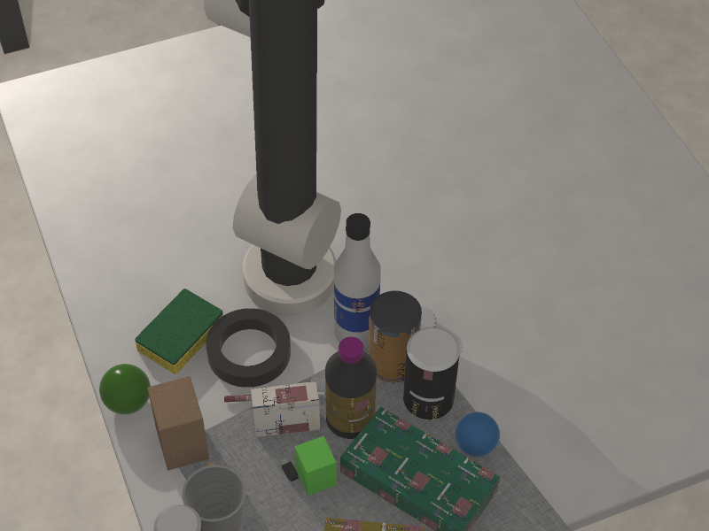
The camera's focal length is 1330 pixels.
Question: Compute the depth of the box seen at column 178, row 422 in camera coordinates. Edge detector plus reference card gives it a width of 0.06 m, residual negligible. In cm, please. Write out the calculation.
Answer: Real size = 6.0 cm (as stated)
Endpoints: (156, 429), (202, 416)
Size in pixels = √((202 − 156)² + (429 − 416)²) = 48 px
Distance from the camera = focal length × real size / size in pixels = 1330 × 6.0 / 48 = 166.2 cm
